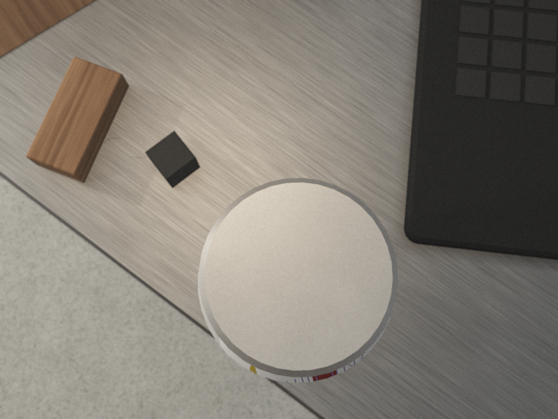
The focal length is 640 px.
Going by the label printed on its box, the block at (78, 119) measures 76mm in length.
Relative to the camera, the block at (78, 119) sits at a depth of 412mm.
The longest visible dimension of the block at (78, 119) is 76mm.
